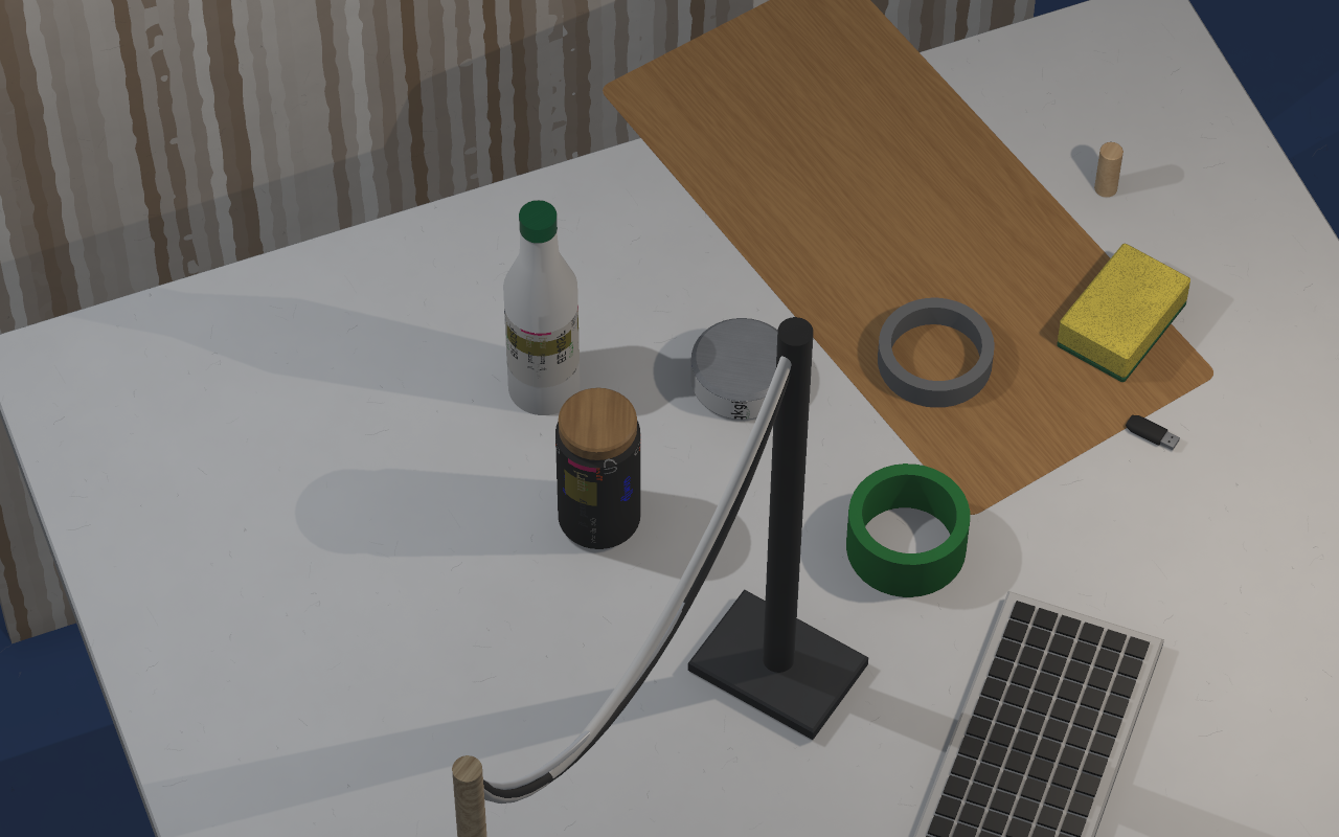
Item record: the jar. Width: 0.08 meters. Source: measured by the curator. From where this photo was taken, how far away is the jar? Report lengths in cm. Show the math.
Physical size = 8.0 cm, as given
Endpoints: (557, 468), (639, 468)
Size in pixels = 639 - 557 = 82 px
Focal length ≈ 3940 px
Distance = focal length · physical size / size in pixels = 3940 · 8.0 / 82 = 384.4 cm
